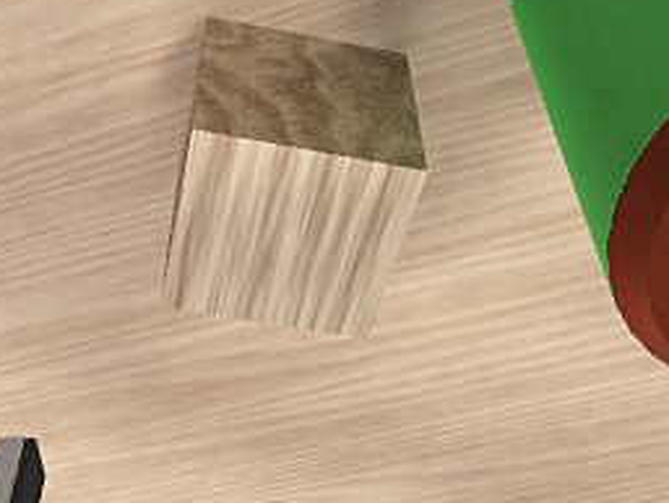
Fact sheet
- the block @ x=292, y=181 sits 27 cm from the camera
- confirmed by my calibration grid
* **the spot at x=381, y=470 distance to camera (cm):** 44
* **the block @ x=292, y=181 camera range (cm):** 27
